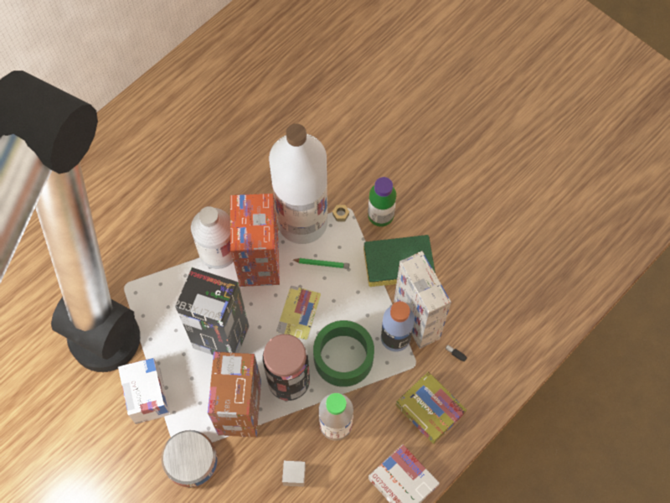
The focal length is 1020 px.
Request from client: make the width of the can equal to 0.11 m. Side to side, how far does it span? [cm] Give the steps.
Depth: about 157.9 cm
Edges: (166, 474), (212, 443)
Size in pixels = sqrt((212 - 166)^2 + (474 - 443)^2) = 55 px
True size = depth * size in pixels / focal length = 157.9 * 55 / 1020 = 8.5 cm
